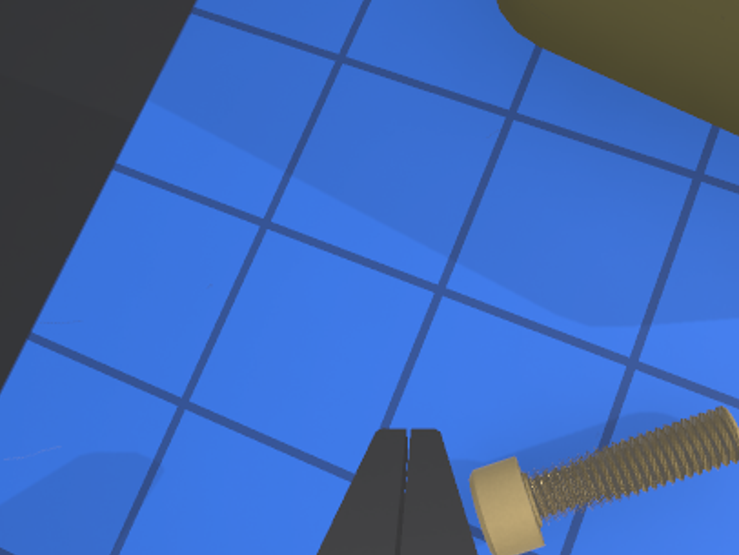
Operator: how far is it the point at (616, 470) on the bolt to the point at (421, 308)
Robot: 57 mm or so.
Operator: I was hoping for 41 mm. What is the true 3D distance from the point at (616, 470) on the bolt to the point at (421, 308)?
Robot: It's about 57 mm.
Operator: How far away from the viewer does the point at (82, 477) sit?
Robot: Maybe 184 mm.
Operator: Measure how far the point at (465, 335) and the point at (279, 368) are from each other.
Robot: Approximately 45 mm.
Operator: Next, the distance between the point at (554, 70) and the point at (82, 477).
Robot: They're about 150 mm apart.
